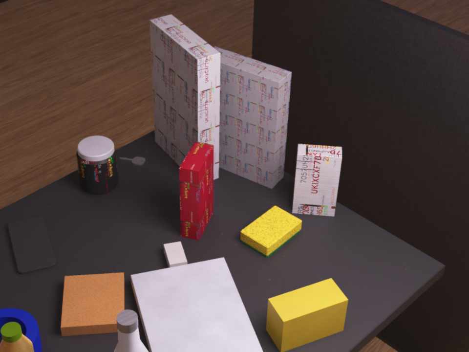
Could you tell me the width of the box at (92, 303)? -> 0.4 feet
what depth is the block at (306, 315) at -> 4.4 feet
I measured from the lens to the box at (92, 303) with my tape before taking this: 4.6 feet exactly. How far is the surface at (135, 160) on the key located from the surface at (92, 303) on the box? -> 1.5 feet
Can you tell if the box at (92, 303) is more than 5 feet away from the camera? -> No
